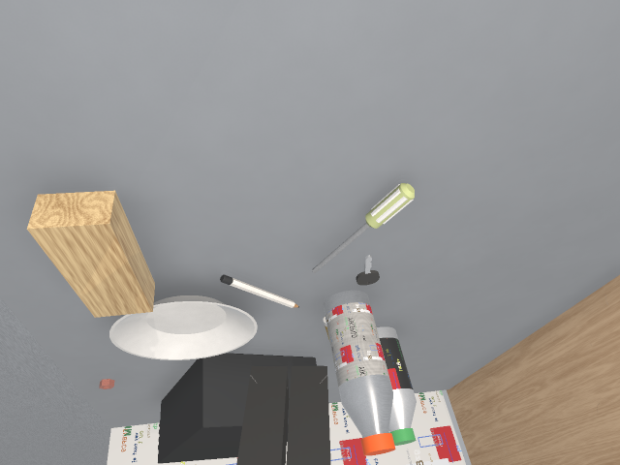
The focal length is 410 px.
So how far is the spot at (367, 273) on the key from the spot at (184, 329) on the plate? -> 213 millimetres
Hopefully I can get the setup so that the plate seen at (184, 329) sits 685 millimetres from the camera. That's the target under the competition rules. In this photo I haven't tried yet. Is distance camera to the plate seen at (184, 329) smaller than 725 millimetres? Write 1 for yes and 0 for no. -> 1
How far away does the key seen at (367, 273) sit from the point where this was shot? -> 417 millimetres
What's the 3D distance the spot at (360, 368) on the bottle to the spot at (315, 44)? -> 299 millimetres
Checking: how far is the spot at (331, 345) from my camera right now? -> 433 millimetres
